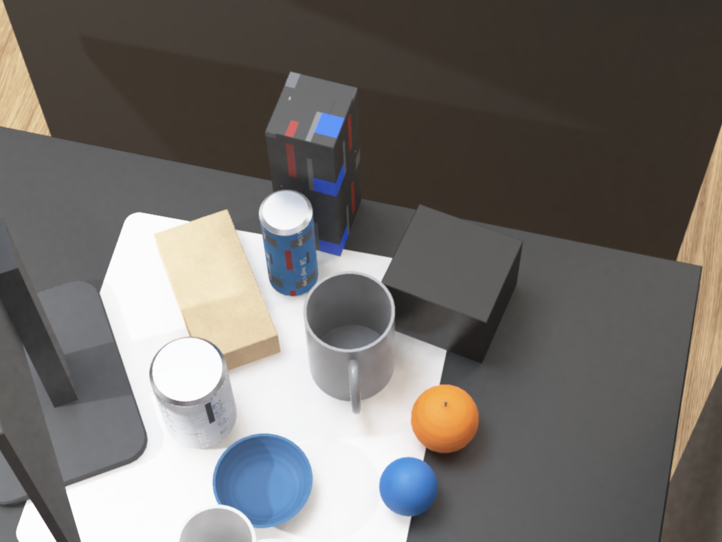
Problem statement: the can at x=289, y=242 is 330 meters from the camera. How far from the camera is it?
It looks closer to 1.43 meters, so I'd double-check that 330 meters.

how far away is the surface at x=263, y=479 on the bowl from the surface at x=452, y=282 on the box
0.27 meters

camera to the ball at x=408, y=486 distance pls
1.37 meters

